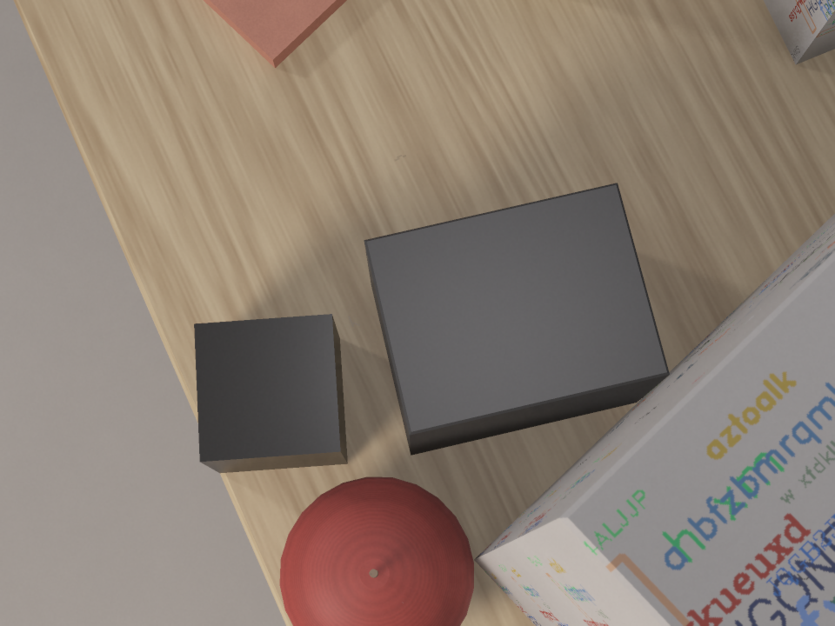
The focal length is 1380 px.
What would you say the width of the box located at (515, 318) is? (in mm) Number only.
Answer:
83
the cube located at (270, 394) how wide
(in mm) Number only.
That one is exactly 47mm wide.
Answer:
47
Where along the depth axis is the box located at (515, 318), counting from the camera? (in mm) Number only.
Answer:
431
